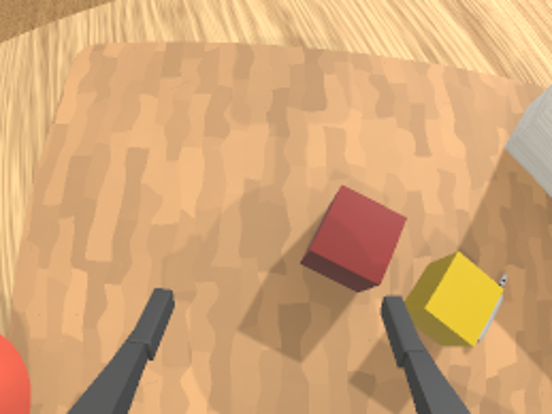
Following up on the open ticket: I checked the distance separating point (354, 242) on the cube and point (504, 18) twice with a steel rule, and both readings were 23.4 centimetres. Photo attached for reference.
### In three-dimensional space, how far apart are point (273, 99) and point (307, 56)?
3.5 centimetres.

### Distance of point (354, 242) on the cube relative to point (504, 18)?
23.4 centimetres.

